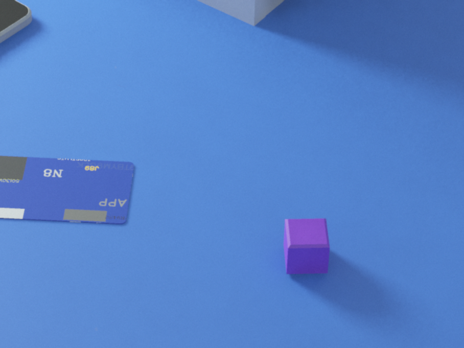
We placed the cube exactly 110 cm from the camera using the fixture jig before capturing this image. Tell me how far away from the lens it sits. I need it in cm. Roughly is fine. 110
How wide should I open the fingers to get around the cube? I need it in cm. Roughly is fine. 3
